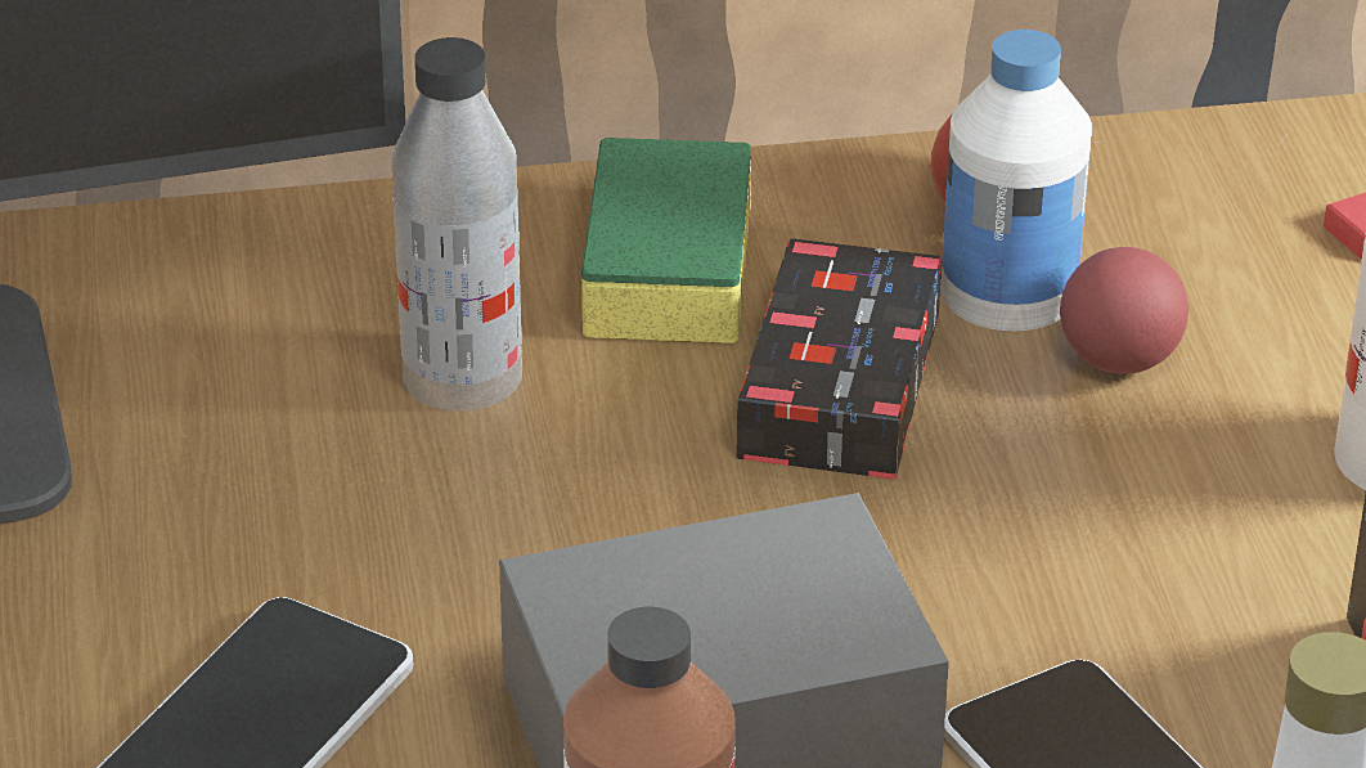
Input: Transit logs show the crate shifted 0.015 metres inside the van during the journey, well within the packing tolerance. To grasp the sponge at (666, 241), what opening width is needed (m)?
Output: About 0.07 metres.
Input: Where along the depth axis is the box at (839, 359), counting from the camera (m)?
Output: About 1.66 metres.
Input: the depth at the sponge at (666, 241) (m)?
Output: About 1.73 metres.
